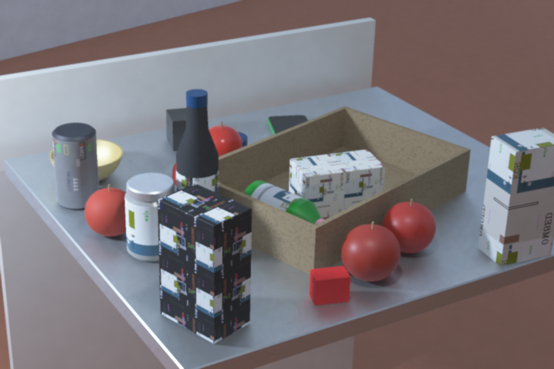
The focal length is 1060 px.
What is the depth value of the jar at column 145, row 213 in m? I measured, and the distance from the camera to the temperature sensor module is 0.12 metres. about 1.46 metres
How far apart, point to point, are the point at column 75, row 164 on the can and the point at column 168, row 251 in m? about 0.34 metres
